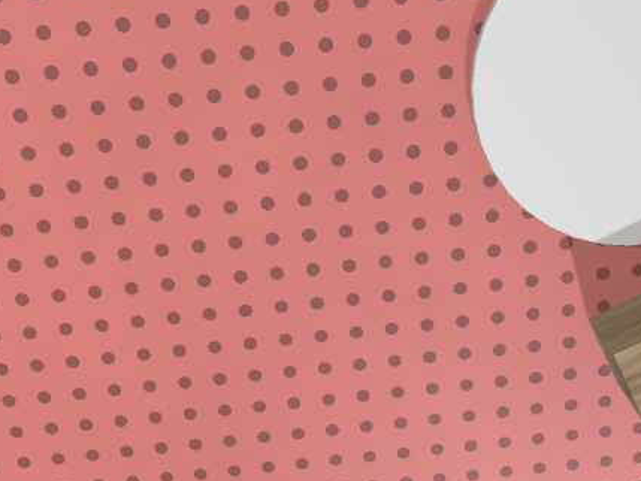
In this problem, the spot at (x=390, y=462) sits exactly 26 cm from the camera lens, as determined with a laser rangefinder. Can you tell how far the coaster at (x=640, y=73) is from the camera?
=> ~21.9 cm
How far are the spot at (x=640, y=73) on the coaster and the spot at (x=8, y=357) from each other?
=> ~18.9 cm
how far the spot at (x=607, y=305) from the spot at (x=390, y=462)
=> ~7.9 cm
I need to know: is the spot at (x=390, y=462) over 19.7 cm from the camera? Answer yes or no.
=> yes
